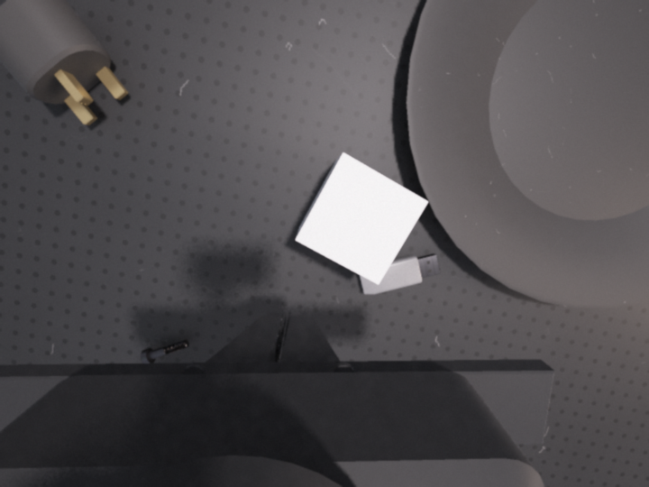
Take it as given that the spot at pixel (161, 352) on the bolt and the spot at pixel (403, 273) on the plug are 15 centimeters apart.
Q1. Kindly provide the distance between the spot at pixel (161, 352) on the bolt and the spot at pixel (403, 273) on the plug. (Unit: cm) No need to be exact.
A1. 15

